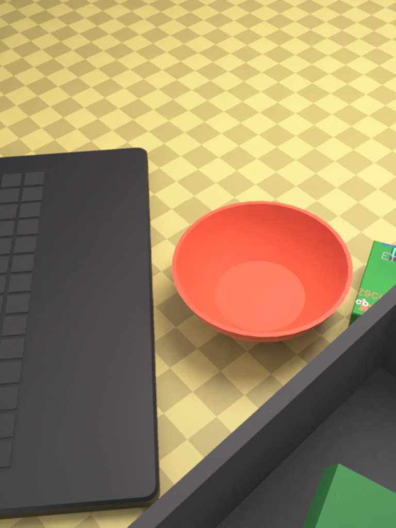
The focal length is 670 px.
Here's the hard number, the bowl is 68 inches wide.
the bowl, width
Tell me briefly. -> It looks closer to 4.8 inches, so I'd double-check that 68 inches.
